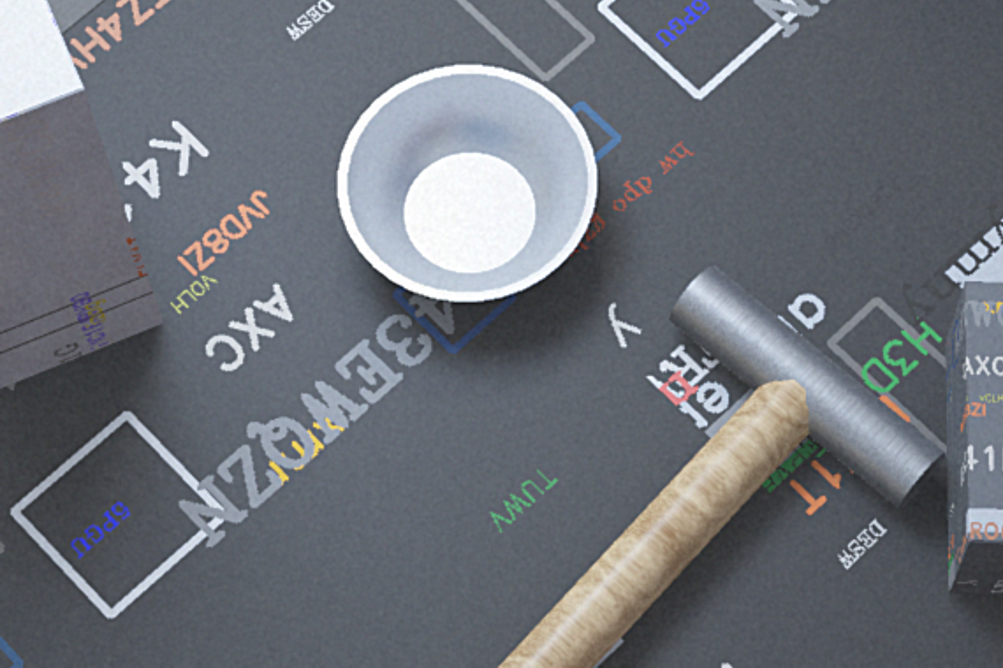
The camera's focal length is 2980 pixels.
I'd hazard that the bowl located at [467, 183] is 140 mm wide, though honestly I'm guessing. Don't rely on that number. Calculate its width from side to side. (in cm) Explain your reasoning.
Depth ≈ 110.5 cm
Endpoints: (380, 270), (554, 96)
Size in pixels = √((554 - 380)² + (270 - 96)²) = 246 px
True size = depth · size in pixels / focal length = 110.5 · 246 / 2980 = 9.1 cm
